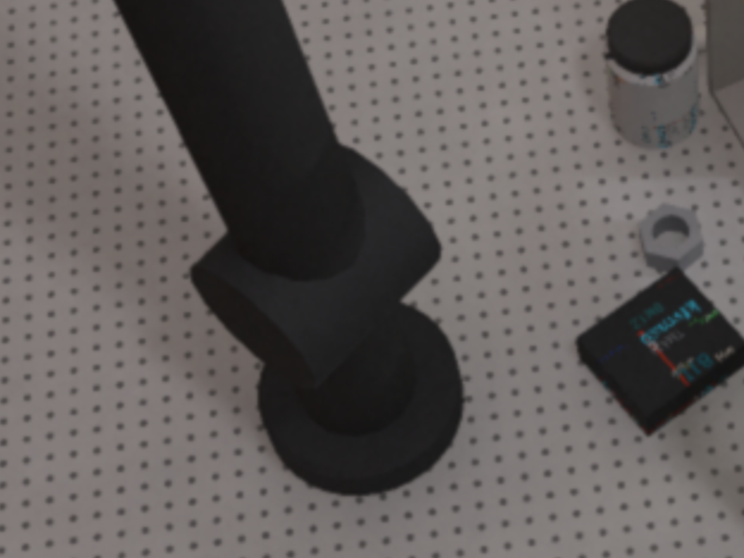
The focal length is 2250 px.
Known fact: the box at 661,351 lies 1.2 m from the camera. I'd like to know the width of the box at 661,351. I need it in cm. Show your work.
Depth ≈ 120.0 cm (given)
Endpoints: (608, 389), (716, 310)
Span in pixels = √((716 − 608)² + (389 − 310)²) = 134 px
Real span = depth × span in pixels ÷ focal length = 120.0 × 134 ÷ 2250 = 7.1 cm
